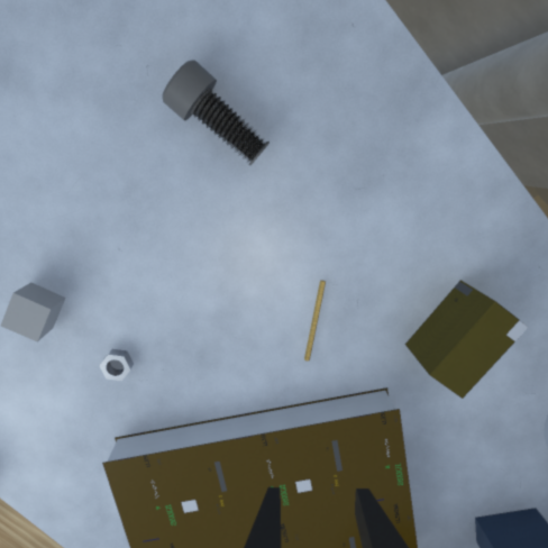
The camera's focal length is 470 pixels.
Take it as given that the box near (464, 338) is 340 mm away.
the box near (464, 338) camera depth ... 340 mm
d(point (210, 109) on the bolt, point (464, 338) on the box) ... 241 mm
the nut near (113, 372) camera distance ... 392 mm
